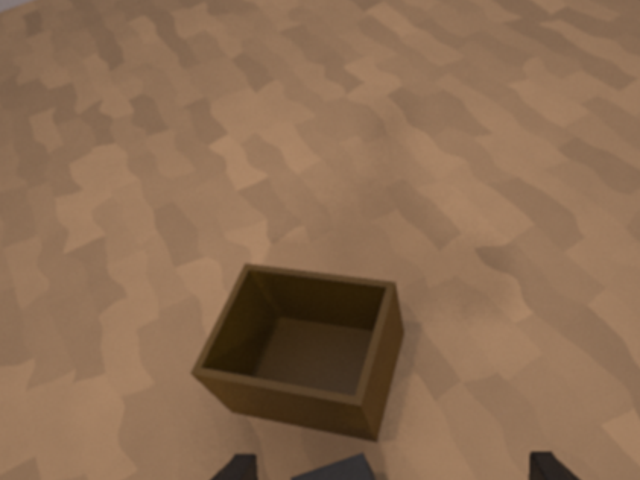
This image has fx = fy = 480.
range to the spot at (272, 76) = 0.539m
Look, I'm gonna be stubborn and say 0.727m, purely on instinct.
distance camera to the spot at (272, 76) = 0.539m
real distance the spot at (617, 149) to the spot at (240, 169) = 0.314m
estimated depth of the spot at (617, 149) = 0.363m
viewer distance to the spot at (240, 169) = 0.449m
